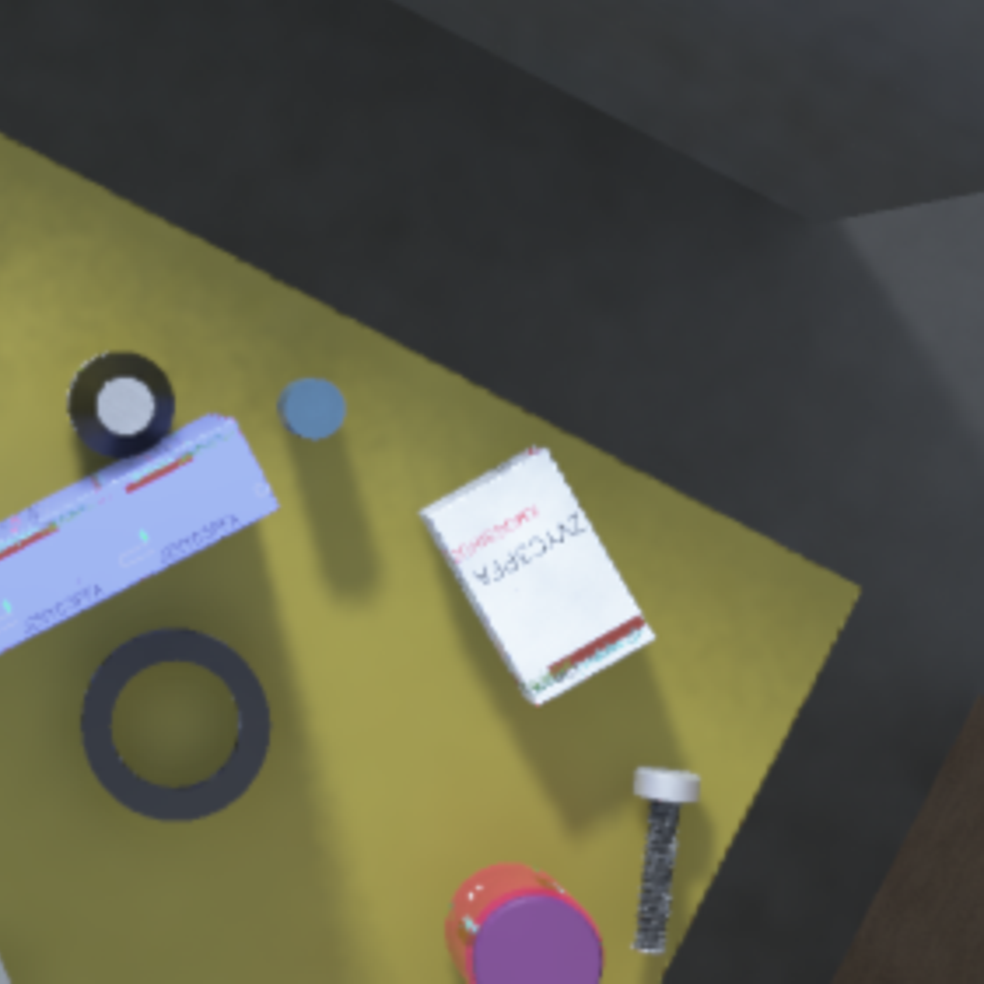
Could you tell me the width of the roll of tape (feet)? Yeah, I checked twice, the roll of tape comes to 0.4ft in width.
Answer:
0.4ft
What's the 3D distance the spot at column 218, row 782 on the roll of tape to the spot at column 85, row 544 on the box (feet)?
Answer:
1.1ft
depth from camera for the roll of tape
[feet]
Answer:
8.6ft
